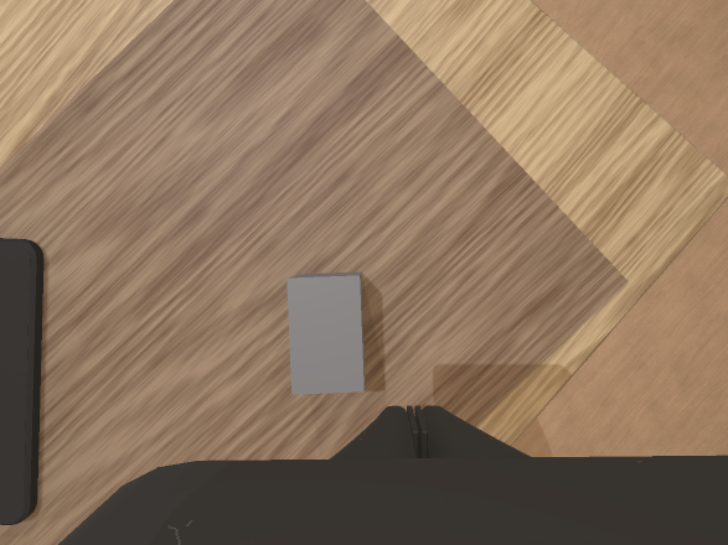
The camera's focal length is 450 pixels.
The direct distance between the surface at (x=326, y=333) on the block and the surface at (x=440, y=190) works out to 9.4 cm.
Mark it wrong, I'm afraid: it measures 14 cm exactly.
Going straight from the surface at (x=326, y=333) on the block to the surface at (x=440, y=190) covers 14 cm.
